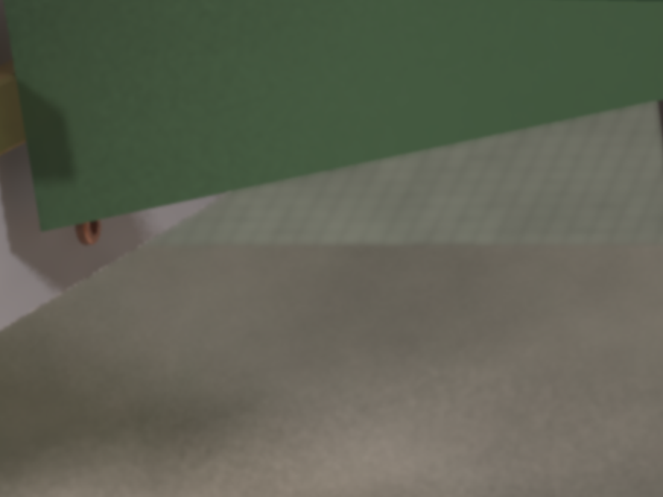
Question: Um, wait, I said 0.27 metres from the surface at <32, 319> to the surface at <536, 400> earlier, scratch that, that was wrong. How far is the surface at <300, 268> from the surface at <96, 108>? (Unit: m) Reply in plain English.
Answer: Just about 0.24 metres.

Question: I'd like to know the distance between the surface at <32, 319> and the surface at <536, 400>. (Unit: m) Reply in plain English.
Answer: 0.099 metres

